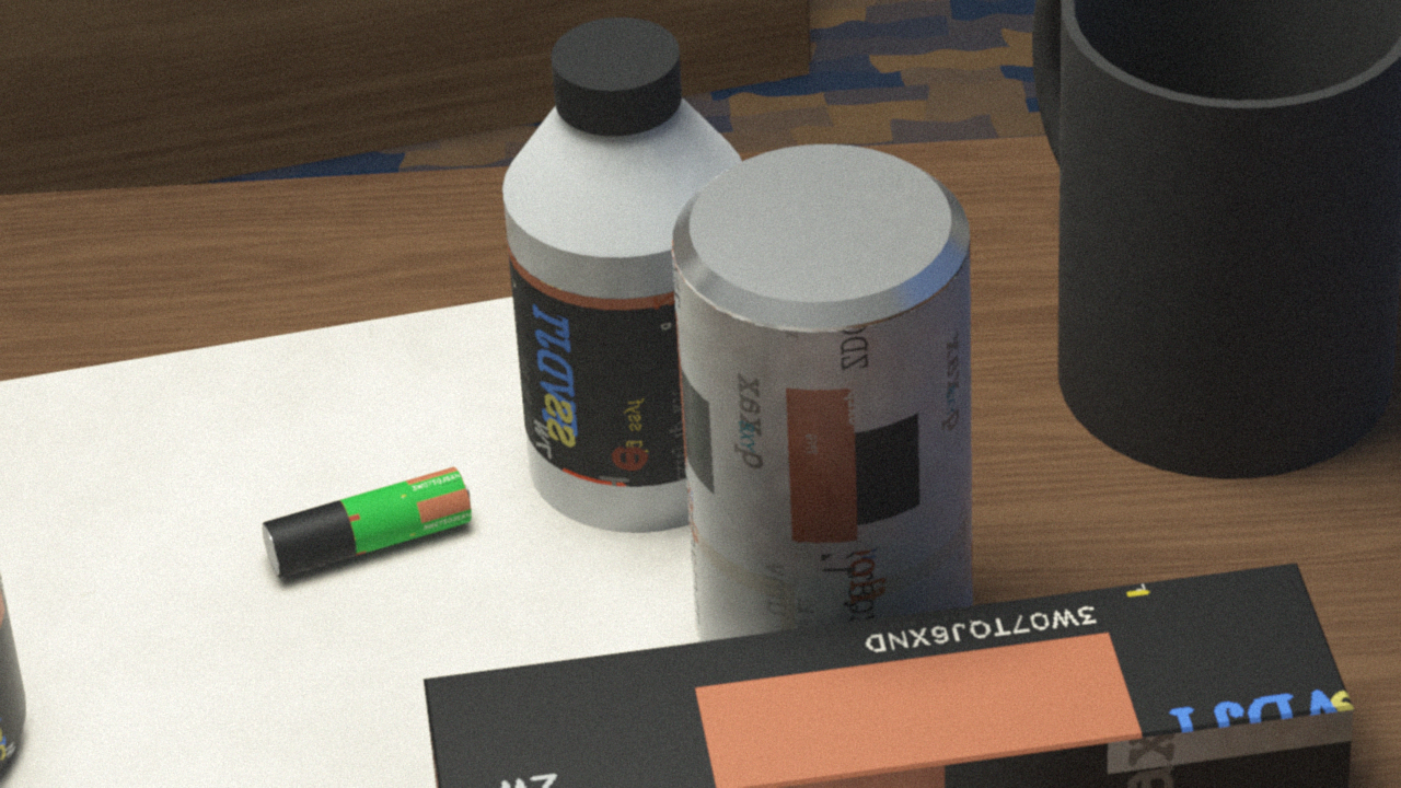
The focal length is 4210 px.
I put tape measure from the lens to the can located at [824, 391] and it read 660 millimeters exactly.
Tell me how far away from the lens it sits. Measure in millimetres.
660
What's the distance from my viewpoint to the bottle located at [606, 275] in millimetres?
710
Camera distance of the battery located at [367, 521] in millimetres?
738
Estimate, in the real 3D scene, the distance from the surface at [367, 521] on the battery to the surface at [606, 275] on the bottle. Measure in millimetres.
67
